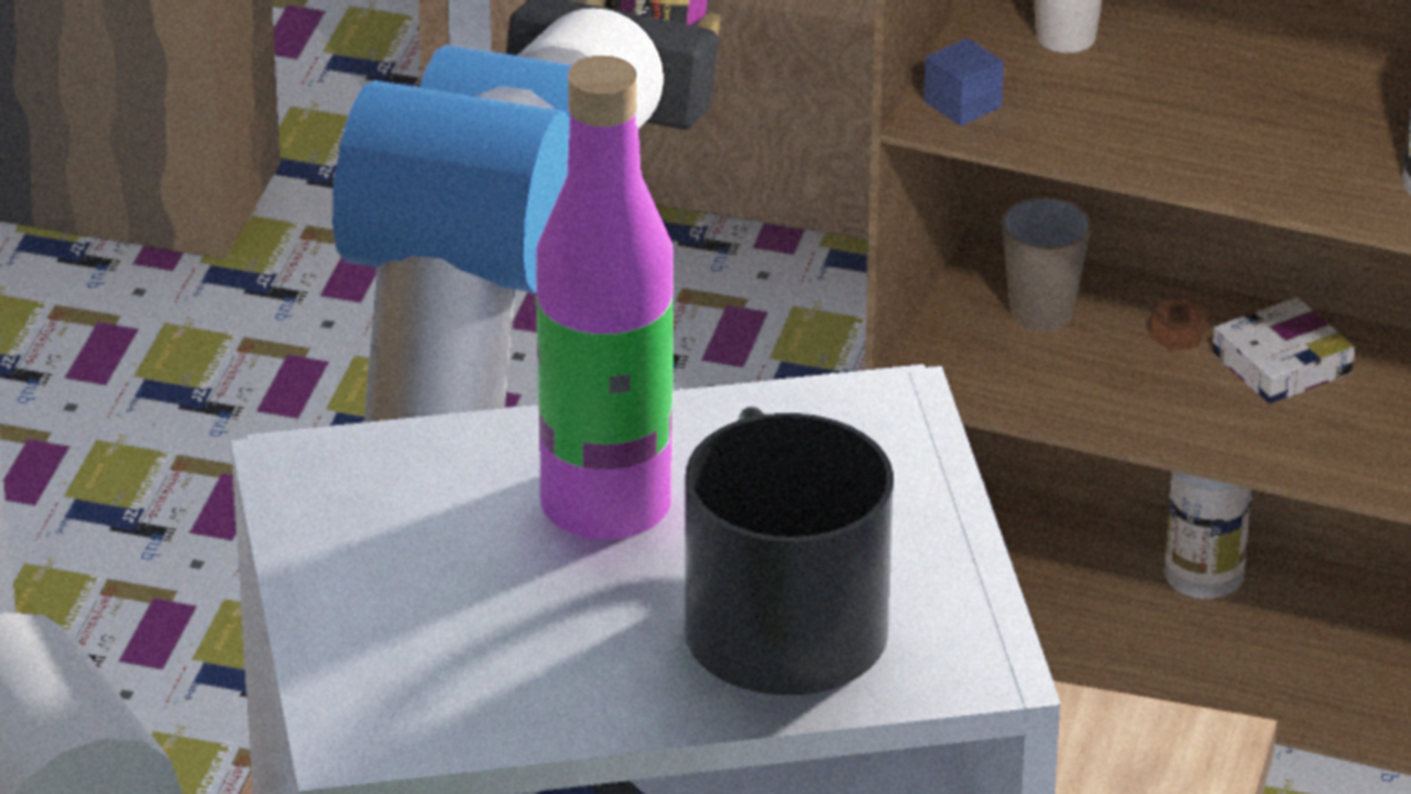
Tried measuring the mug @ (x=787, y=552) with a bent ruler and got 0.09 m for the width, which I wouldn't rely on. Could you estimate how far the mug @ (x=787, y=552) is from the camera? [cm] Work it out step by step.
Real size ≈ 9.0 cm
Edges: (684, 548), (891, 553)
Size in pixels = √((891 - 684)² + (553 - 548)²) = 207 px
Focal length ≈ 5690 px
Distance = focal length · real size / size in pixels = 5690 · 9.0 / 207 = 247.4 cm
